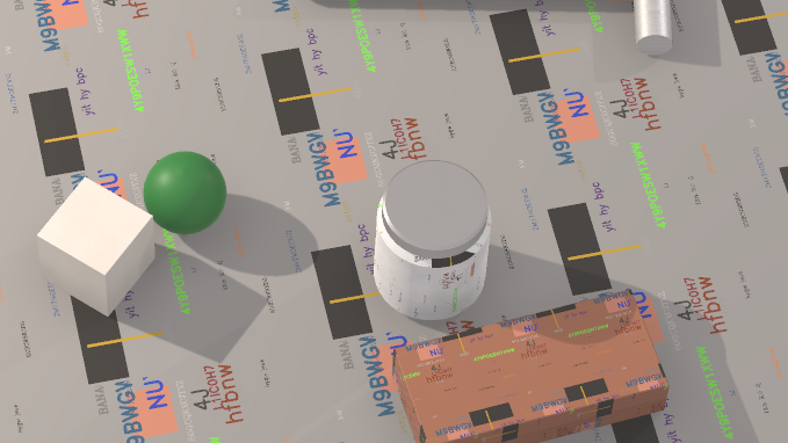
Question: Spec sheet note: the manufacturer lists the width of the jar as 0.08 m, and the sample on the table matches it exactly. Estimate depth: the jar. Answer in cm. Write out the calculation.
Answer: True size: about 8.0 cm, as given
Edge pixels: (376, 236), (489, 243)
Size in pixels = sqrt((489 - 376)^2 + (243 - 236)^2) = 113 px
Focal length: about 3440 px
Depth = focal length * true size / size in pixels = 3440 * 8.0 / 113 = 243.5 cm
